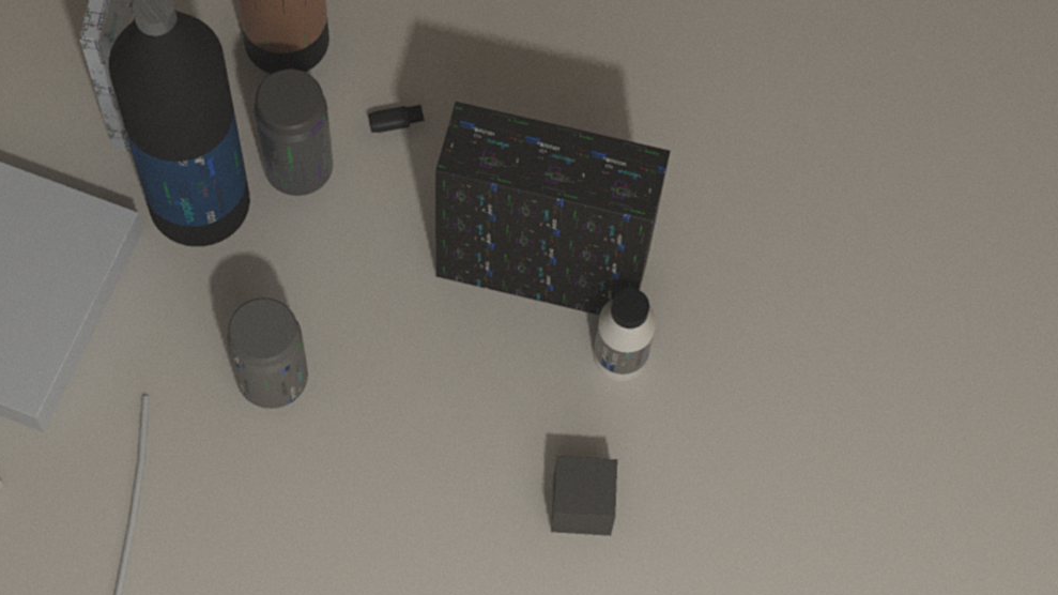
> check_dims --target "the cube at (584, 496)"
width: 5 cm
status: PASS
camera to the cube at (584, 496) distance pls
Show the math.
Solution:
Actual span ≈ 5.0 cm, as given
Edges: (553, 493), (615, 497)
Span in the image = √((615 − 553)² + (497 − 493)²) = 62 px
Focal length ≈ 2140 px
Depth = focal length × actual span / span in the image = 2140 × 5.0 / 62 = 172.6 cm
